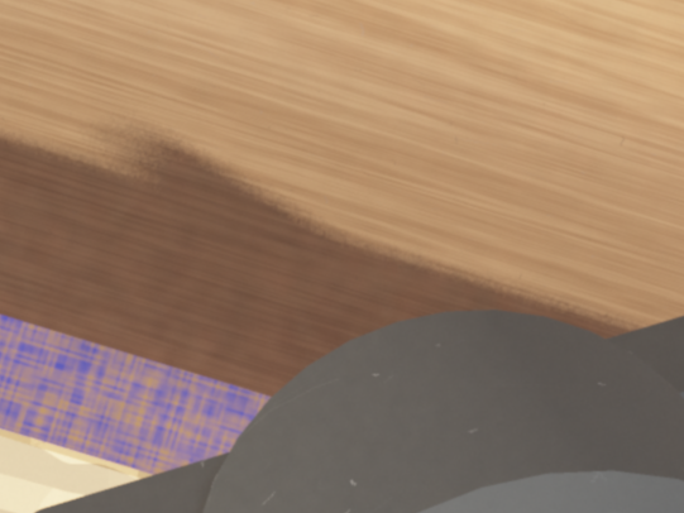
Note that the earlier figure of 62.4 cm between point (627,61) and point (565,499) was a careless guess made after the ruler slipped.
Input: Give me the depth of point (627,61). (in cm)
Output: about 49.1 cm
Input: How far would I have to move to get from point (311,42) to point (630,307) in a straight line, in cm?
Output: about 23.4 cm
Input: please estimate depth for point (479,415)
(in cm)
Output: about 20.9 cm
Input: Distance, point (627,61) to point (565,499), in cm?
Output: about 31.5 cm
